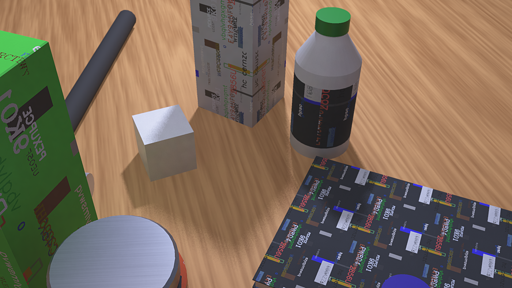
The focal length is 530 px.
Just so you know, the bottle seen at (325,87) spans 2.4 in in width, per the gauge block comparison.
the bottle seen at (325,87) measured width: 2.4 in
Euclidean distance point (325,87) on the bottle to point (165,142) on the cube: 6.1 in
